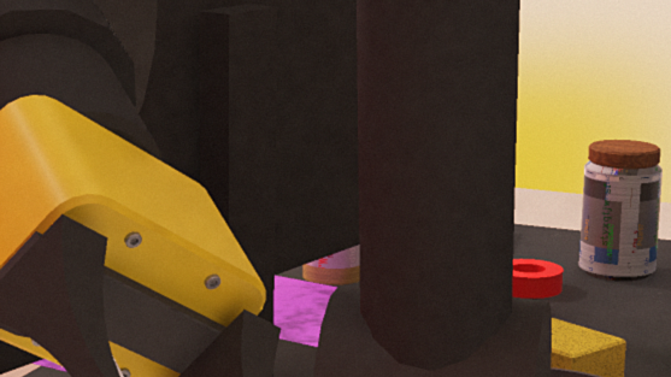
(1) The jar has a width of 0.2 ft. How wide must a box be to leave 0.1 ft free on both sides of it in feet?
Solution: 0.4 ft.
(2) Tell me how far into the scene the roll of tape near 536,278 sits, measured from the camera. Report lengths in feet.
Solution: 4.5 ft.
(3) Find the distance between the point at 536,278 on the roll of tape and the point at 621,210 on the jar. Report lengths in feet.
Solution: 0.3 ft.
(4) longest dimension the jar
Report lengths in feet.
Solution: 0.4 ft.
